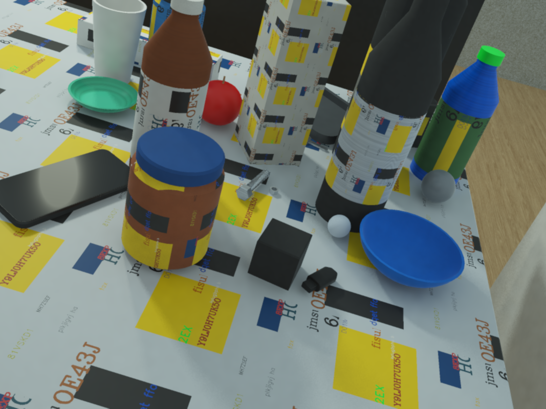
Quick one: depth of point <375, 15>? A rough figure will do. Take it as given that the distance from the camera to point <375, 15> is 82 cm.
82 cm, going by the figure you gave.
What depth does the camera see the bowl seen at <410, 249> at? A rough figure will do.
47 cm.
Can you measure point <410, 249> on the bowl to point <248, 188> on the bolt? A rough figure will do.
14 cm
